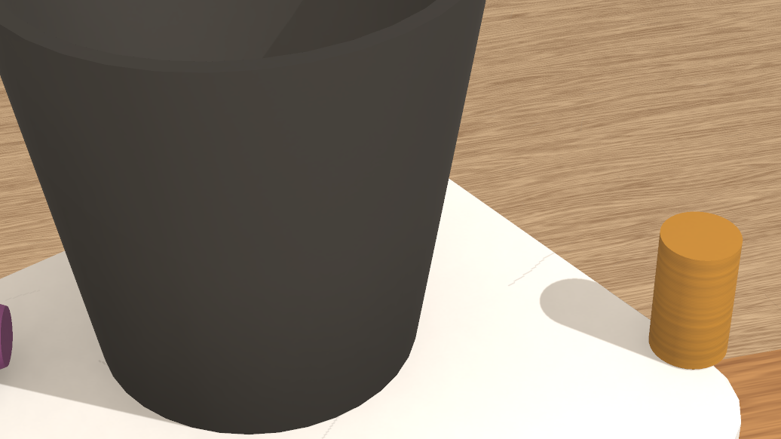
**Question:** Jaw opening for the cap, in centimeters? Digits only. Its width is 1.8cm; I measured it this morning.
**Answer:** 1.8

